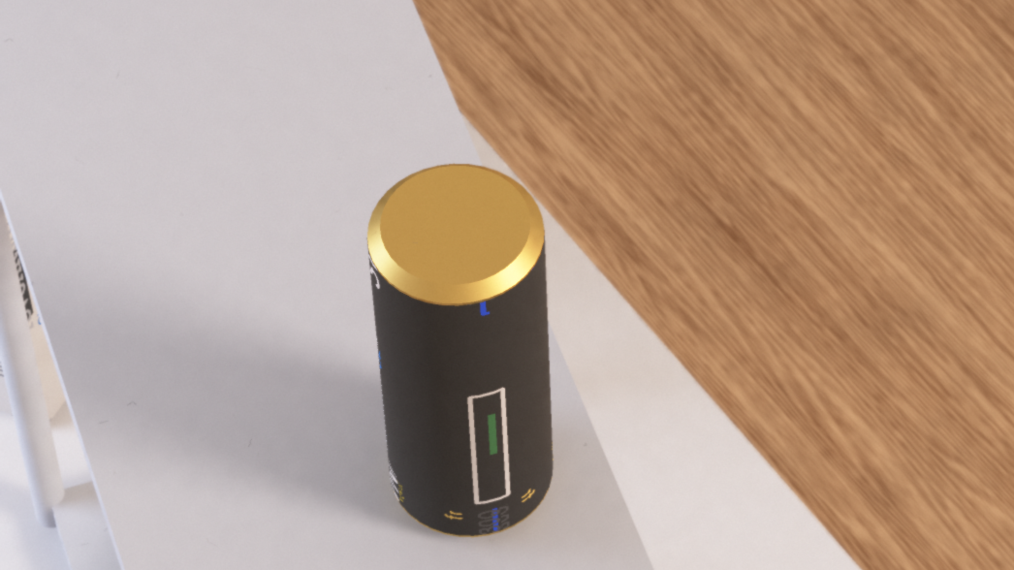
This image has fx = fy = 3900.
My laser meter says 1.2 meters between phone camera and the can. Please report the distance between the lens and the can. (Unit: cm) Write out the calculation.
Depth = 120.0 cm (as stated)
So the depth is 120.0 cm.
